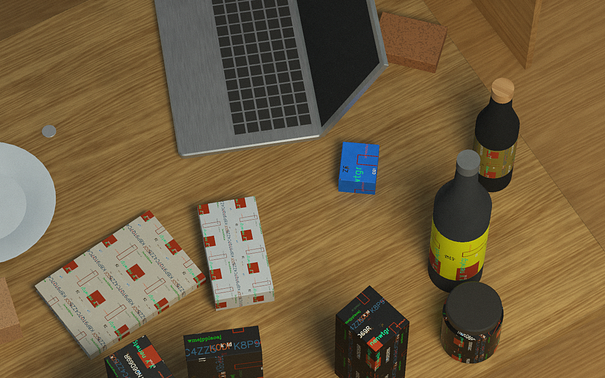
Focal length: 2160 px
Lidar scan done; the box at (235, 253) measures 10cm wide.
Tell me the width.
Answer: 10cm
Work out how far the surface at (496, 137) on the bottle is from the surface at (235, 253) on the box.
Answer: 48cm
